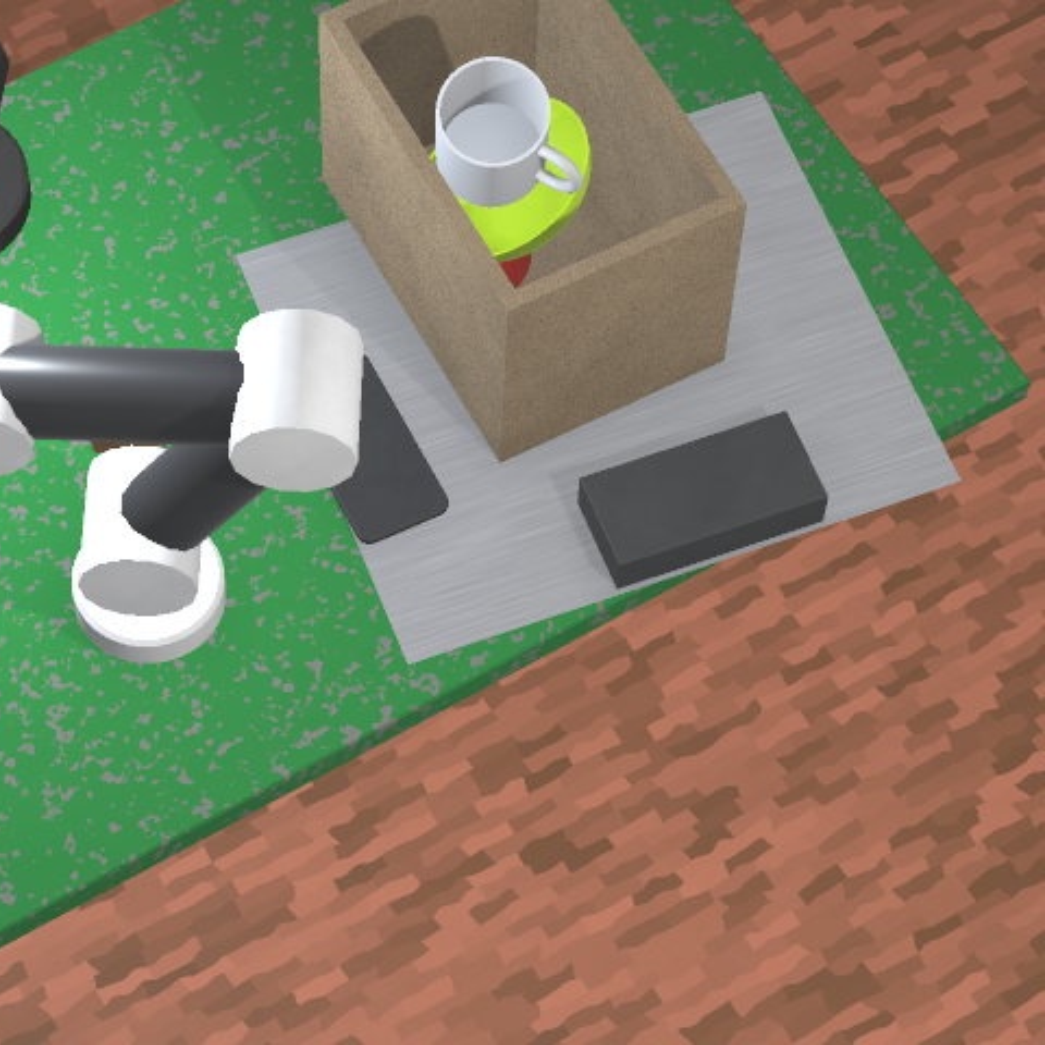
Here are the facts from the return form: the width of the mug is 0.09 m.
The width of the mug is 0.09 m.
